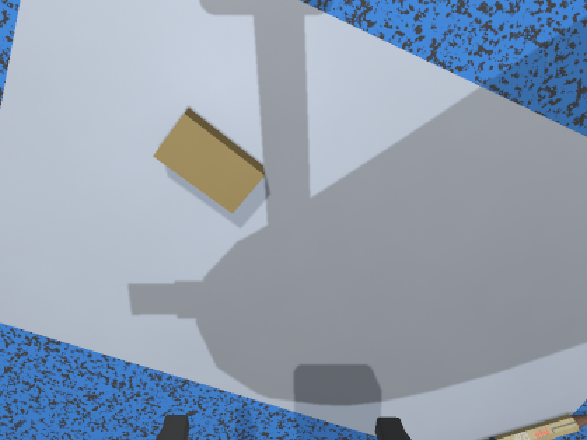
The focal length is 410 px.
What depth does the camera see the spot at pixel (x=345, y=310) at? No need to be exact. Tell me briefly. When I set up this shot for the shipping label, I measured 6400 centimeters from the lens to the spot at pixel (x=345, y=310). That 6400 centimeters doesn't fit this picture. I'd estimate 24 centimeters.
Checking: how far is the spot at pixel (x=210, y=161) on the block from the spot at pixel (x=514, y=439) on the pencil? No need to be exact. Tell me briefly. About 26 centimeters.
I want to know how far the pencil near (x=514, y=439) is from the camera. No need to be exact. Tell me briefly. Somewhere near 28 centimeters.
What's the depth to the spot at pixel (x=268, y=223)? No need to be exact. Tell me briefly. About 21 centimeters.
